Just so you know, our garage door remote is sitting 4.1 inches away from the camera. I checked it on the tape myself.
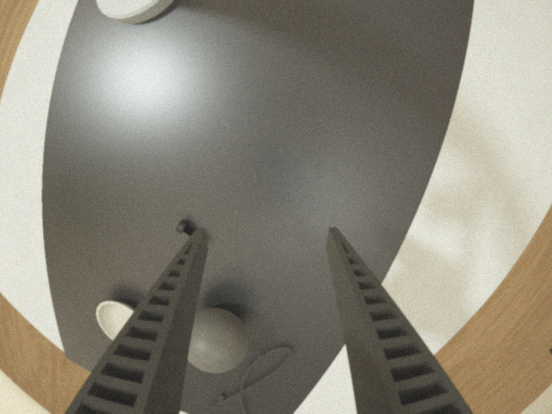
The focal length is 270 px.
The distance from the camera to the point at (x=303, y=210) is 9.1 inches.
